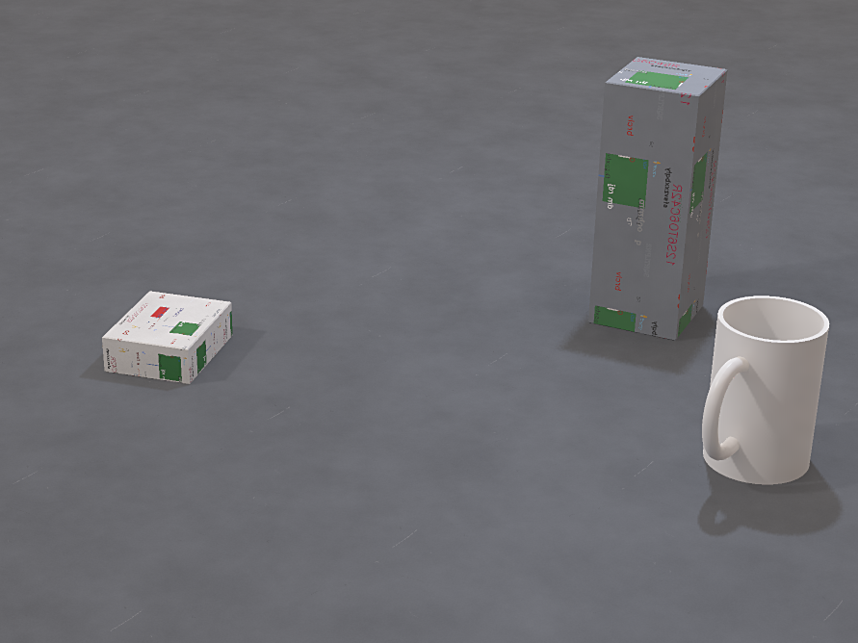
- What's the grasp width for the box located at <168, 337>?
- about 0.086 m
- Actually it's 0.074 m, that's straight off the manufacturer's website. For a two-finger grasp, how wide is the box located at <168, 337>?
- 0.074 m
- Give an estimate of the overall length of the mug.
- about 0.105 m
